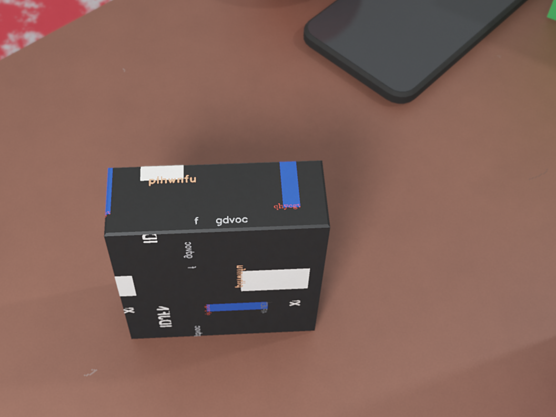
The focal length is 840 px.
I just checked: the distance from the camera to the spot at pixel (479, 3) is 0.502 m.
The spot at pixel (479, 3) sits 0.502 m from the camera.
